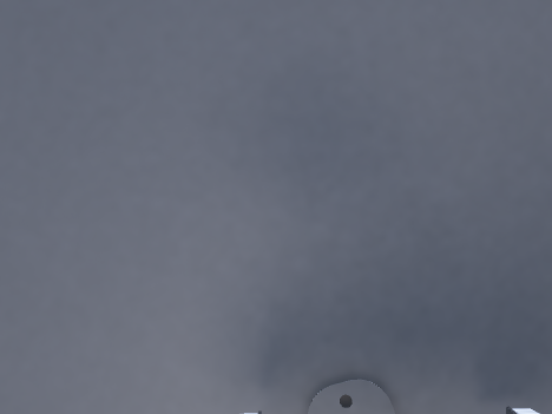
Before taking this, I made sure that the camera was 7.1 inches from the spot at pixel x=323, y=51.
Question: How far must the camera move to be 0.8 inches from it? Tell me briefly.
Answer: That comes to 6.3 inches.

